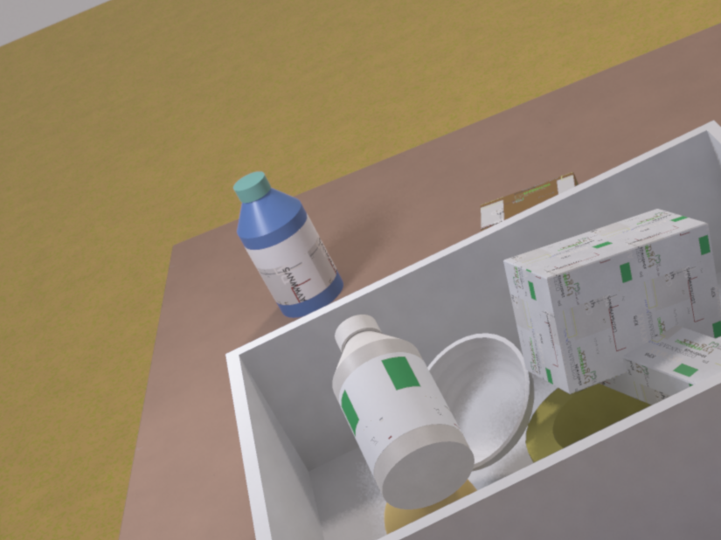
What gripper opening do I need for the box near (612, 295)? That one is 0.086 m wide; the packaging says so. 0.086 m
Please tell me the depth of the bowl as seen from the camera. 1.057 m
